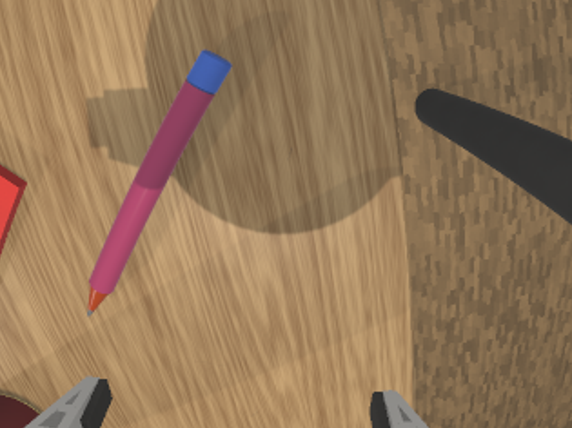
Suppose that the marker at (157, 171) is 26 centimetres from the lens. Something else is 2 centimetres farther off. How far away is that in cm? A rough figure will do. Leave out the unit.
28

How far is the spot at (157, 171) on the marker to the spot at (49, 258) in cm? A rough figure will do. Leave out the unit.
12

